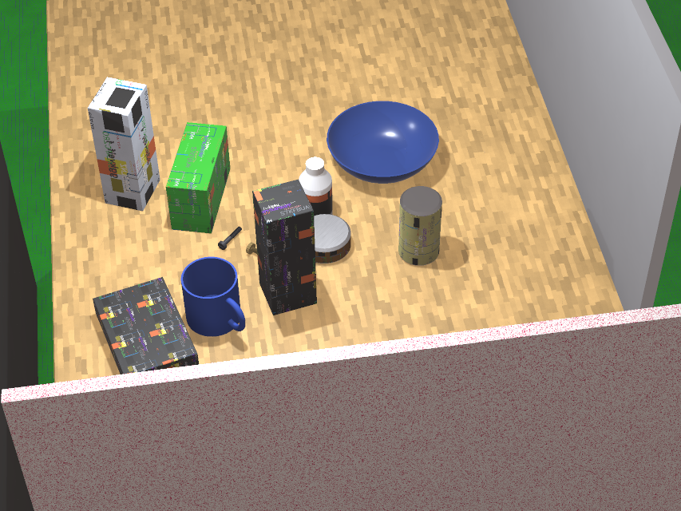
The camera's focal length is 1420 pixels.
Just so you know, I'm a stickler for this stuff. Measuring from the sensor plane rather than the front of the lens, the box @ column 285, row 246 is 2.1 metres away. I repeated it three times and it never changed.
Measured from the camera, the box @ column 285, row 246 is 2.1 metres away.
